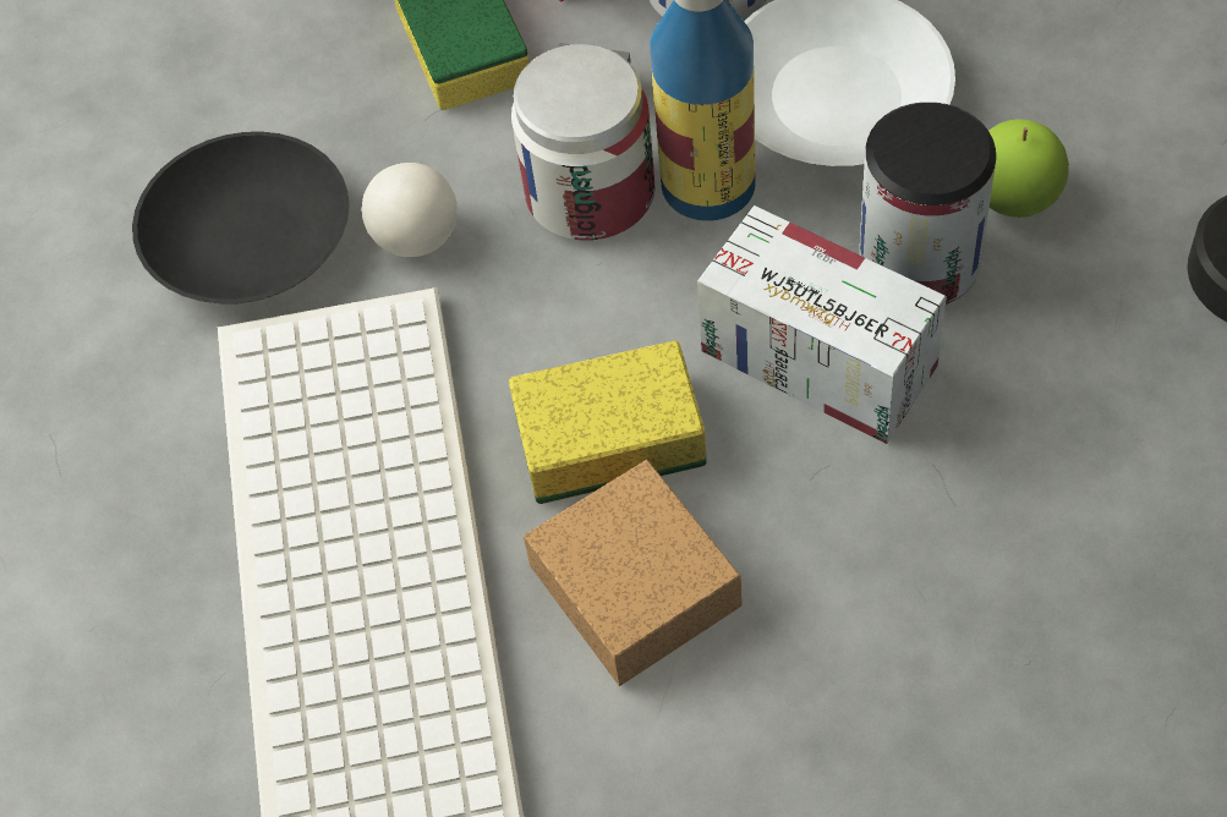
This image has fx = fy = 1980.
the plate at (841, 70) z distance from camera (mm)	1285
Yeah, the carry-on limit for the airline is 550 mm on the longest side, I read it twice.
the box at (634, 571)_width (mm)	85
